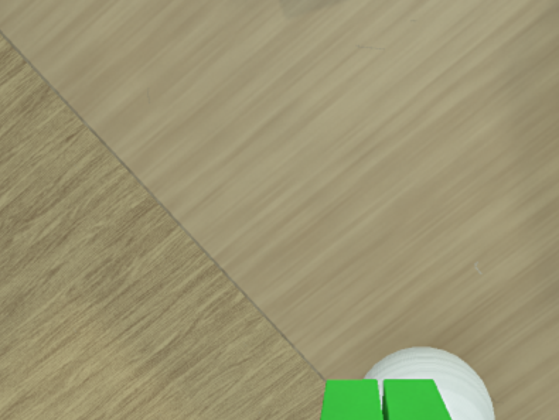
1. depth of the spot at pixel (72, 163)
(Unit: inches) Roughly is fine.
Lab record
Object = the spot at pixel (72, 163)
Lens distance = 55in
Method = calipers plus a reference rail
55in
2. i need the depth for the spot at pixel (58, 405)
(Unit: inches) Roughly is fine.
61in
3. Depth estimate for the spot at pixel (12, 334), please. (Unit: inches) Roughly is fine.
59in
